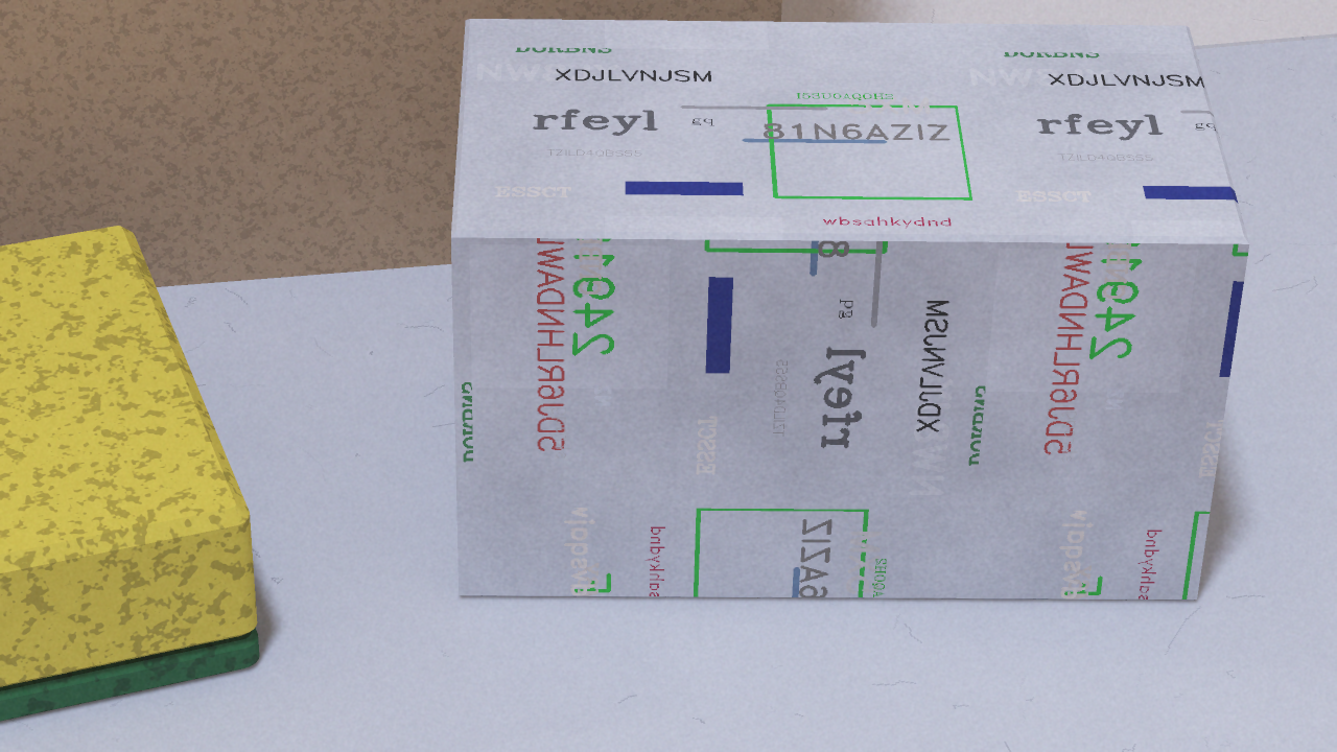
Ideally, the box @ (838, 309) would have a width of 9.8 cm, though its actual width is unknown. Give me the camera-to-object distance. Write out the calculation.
Actual size ≈ 12.1 cm
Edge pixels: (453, 307), (1239, 312)
Apparent size = √((1239 − 453)² + (312 − 307)²) = 786 px
Focal length ≈ 3340 px
Depth = focal length × actual size ÷ apparent size = 3340 × 12.1 ÷ 786 = 51.4 cm
